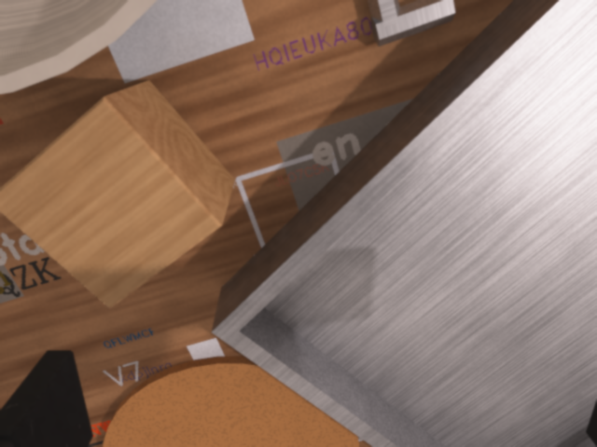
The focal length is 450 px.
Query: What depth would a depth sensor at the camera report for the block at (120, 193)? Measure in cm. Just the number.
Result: 9.6
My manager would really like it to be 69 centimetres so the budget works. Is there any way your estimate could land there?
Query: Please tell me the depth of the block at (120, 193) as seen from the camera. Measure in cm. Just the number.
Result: 9.6
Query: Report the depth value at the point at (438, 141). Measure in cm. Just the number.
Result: 10.7
